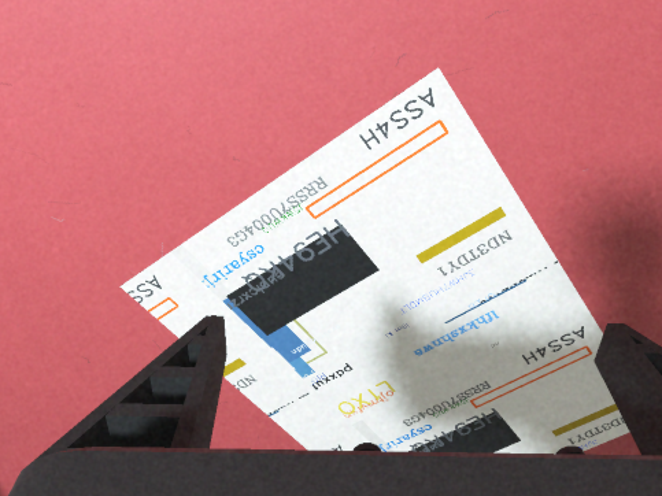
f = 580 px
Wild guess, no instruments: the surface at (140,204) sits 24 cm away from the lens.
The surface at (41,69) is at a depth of 26.6 cm.
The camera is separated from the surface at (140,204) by 30.5 cm.
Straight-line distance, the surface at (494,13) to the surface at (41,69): 20.5 cm.
